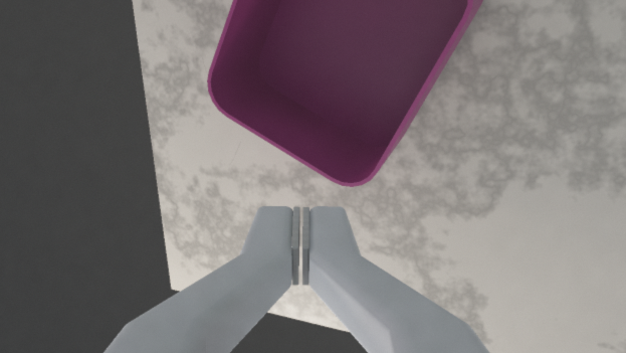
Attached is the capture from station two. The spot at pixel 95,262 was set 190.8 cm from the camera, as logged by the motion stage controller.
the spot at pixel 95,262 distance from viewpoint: 190.8 cm
